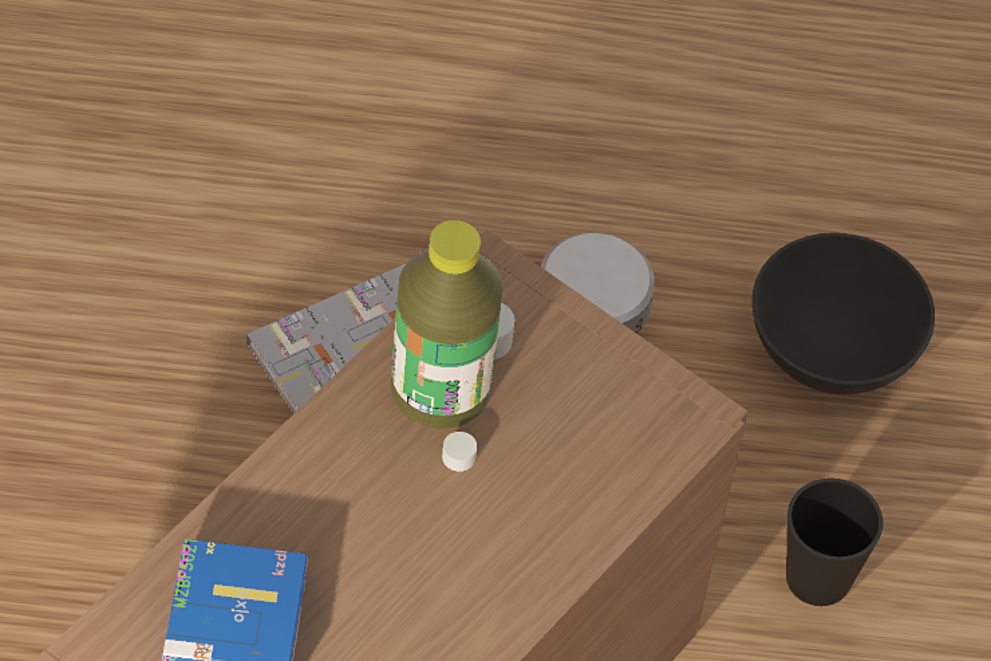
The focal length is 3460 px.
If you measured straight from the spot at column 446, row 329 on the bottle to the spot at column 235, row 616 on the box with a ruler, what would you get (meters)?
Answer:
0.21 meters
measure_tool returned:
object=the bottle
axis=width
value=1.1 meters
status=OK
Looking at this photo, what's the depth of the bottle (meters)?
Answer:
2.07 meters
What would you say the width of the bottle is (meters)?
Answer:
Roughly 0.06 meters. The 1.1 meters figure must have the wrong number or unit.
